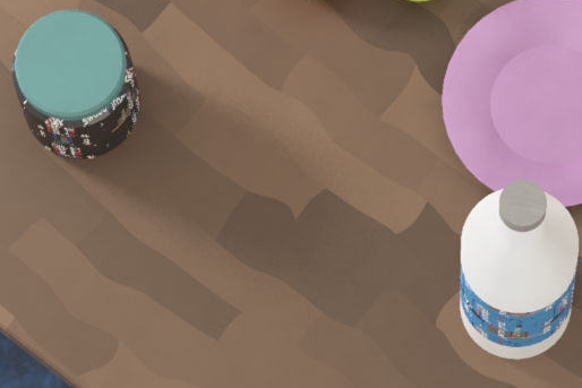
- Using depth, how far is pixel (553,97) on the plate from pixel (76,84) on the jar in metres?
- approx. 0.34 m
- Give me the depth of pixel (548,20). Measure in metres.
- approx. 3.28 m
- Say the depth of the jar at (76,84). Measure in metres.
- approx. 3.17 m
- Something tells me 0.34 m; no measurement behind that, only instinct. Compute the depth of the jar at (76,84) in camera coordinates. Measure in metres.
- approx. 3.17 m
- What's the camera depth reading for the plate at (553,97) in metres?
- approx. 3.27 m
